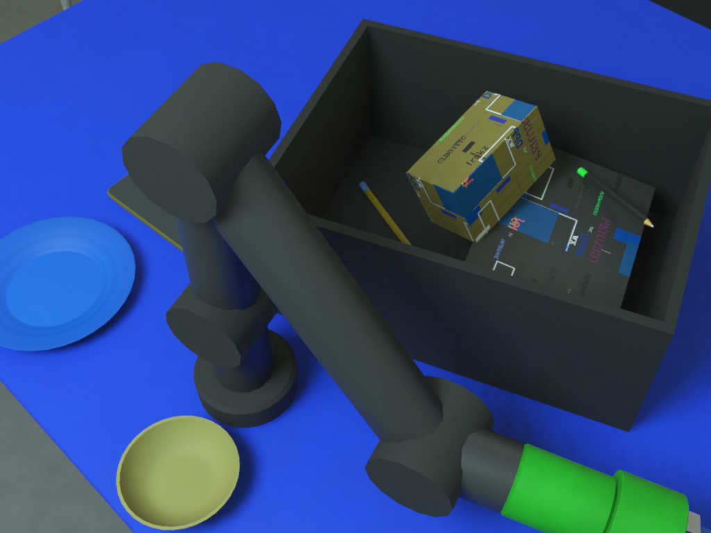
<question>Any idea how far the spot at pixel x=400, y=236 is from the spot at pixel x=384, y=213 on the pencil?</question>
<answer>~1.6 in</answer>
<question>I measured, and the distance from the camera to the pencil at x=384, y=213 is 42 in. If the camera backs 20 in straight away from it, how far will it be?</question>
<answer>62 in</answer>
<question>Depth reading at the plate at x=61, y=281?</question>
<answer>~40.3 in</answer>
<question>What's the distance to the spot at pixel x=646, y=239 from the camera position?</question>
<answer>~40.9 in</answer>
